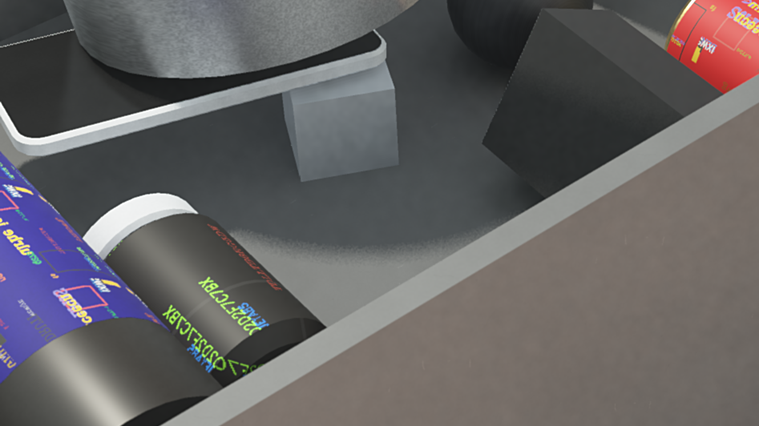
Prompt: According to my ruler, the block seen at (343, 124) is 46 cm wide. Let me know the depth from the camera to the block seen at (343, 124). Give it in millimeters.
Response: about 735 mm

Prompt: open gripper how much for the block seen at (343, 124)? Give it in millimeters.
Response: I think there's been a mix-up: it looks like 46 mm, not 46 cm.

